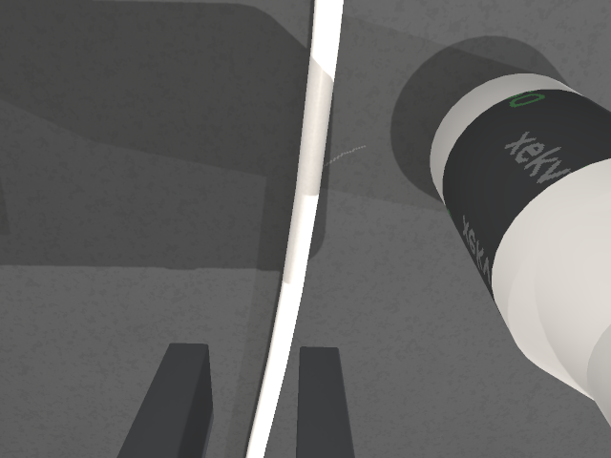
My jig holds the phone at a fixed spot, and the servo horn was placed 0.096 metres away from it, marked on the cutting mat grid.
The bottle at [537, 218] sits 0.086 metres from the camera.
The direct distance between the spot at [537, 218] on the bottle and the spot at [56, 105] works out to 0.118 metres.
